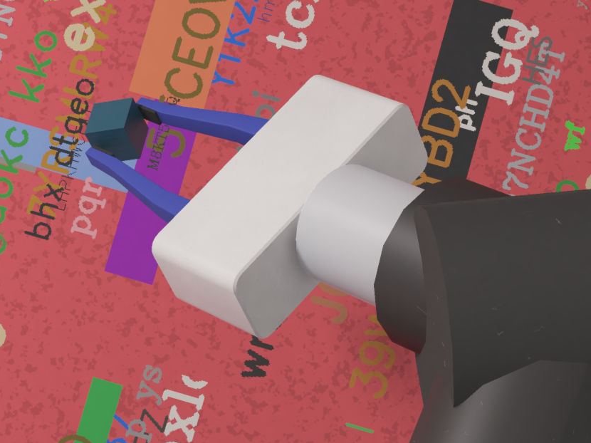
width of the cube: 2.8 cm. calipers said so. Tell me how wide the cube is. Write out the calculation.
Real span ≈ 2.8 cm, as given
Answer: 2.8 cm
